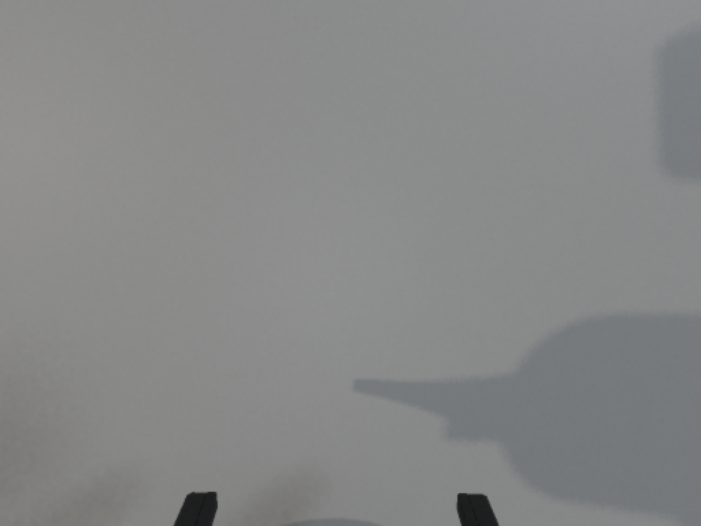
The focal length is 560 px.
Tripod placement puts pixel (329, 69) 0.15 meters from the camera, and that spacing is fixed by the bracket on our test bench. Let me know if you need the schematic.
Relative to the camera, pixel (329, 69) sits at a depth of 0.15 meters.
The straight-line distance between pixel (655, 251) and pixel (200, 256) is 0.13 meters.
